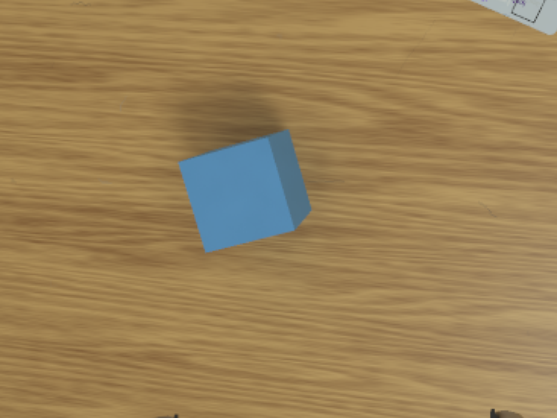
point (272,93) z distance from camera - 32 cm
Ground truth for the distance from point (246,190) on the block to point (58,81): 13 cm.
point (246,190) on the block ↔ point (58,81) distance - 13 cm
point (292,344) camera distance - 34 cm
